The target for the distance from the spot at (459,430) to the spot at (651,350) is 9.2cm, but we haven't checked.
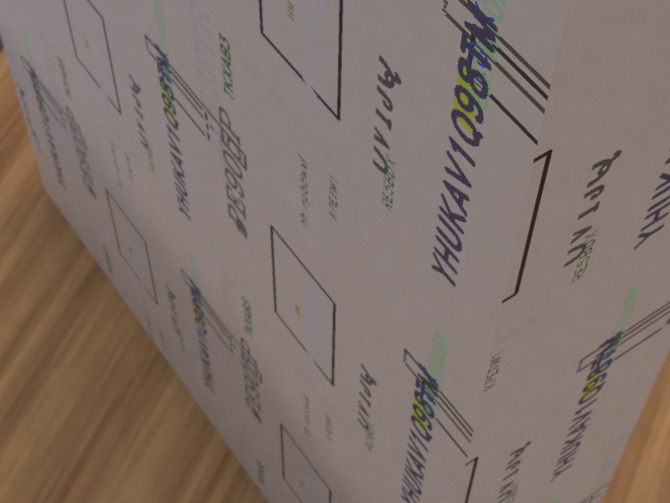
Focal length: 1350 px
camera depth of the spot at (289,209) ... 24.4cm.
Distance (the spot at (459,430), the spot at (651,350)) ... 4.6cm.
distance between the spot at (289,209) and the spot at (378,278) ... 2.9cm.
